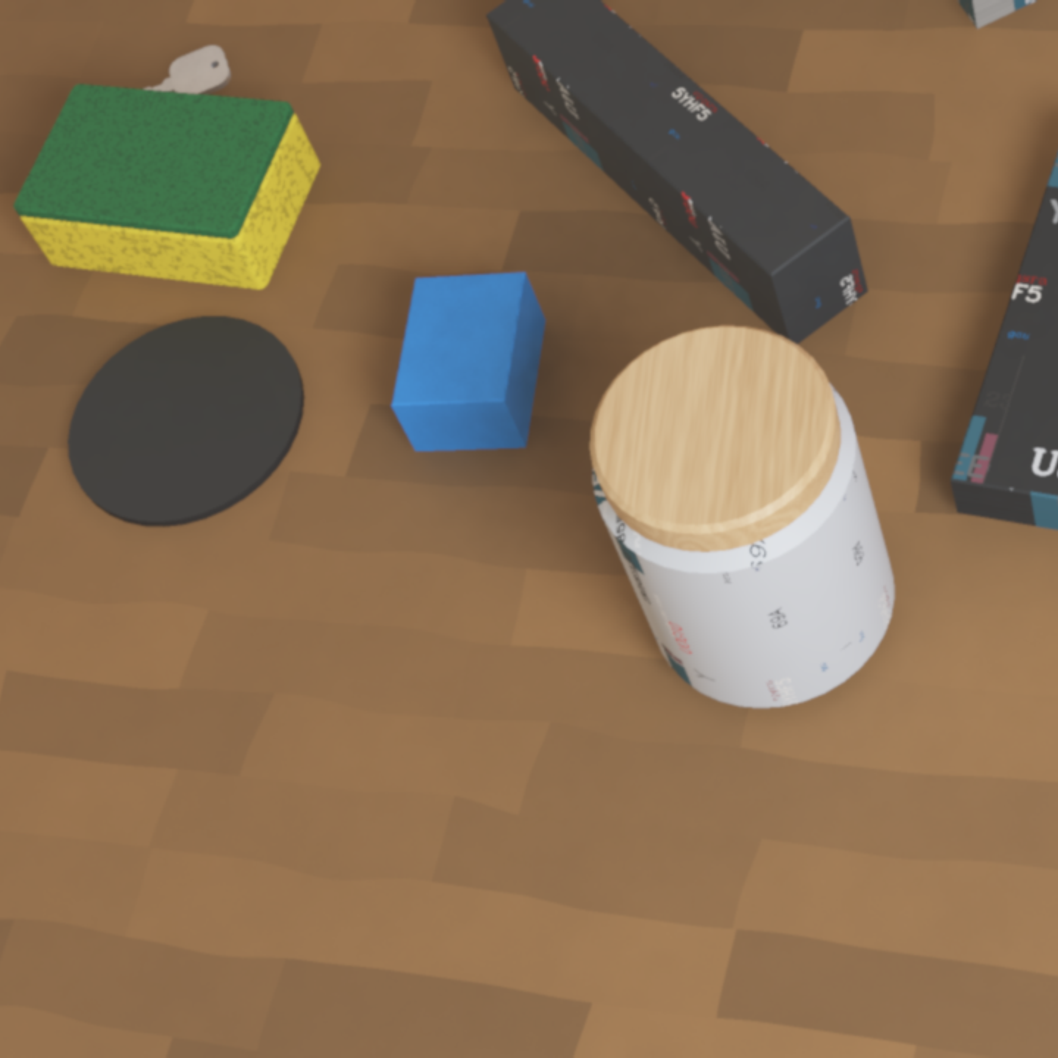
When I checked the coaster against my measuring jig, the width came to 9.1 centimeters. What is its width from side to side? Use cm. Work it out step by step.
True size ≈ 9.1 cm (your figure)
There's nothing to calculate: the width is 9.1 cm.
